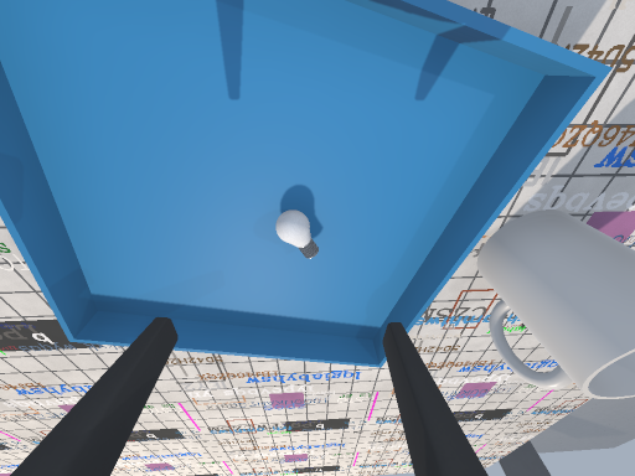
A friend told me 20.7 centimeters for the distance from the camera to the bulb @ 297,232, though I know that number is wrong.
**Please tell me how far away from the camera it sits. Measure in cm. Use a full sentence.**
The bulb @ 297,232 is at a depth of 15.1 centimeters.

